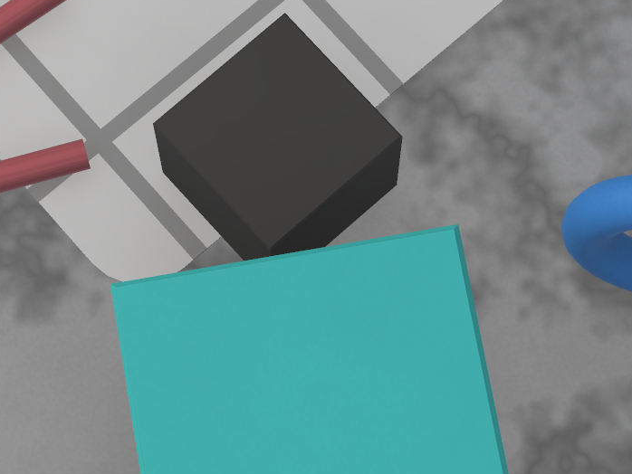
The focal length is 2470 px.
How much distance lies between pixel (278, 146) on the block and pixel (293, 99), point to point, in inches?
0.4 in
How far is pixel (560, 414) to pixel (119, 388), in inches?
3.5 in
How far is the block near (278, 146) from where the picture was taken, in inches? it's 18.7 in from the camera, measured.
18.7 in
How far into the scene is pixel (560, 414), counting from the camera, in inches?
19.6 in
